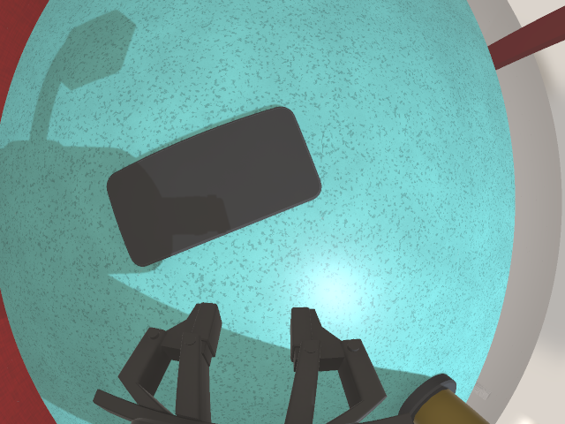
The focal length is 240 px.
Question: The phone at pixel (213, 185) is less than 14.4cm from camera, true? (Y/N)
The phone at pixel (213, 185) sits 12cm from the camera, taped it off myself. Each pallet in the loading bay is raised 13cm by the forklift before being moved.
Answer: Y.

